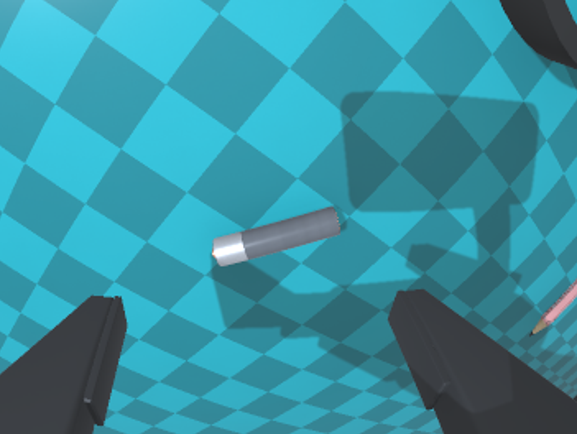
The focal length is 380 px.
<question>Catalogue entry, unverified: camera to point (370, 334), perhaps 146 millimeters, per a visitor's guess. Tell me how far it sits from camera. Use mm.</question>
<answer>around 186 millimeters</answer>
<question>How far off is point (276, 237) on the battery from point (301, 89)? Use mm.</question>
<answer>around 50 millimeters</answer>
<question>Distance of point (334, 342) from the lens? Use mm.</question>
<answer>around 185 millimeters</answer>
